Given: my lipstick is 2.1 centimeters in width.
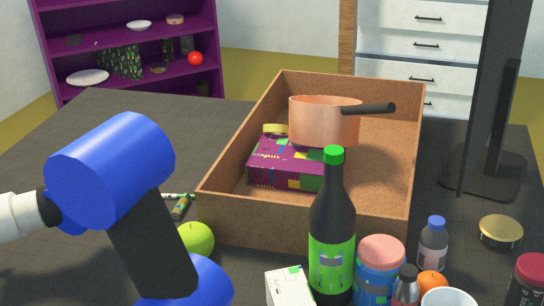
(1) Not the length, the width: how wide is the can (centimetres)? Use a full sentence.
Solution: Width-wise, the can comes in at 8.2 centimeters.
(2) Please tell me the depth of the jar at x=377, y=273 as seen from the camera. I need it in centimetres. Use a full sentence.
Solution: Measured from the camera, the jar at x=377, y=273 is 88 centimeters away.
